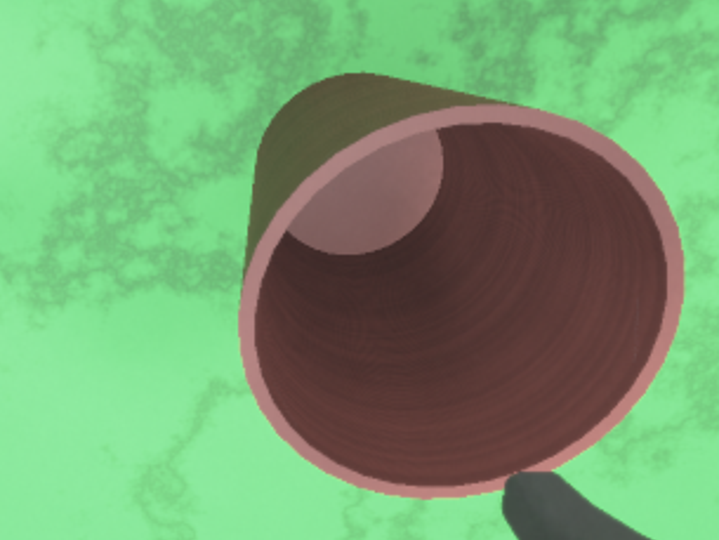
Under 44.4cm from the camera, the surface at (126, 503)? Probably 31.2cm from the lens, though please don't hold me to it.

Yes.

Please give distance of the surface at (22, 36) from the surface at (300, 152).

9.9cm.

